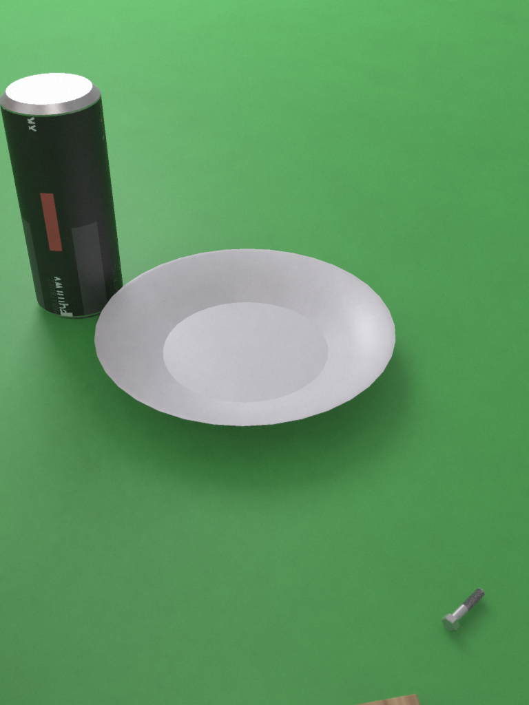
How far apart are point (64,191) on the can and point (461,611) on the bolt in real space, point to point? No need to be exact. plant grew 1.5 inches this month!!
12 inches
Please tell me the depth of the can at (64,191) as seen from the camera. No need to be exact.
18 inches
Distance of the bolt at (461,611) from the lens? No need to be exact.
14 inches
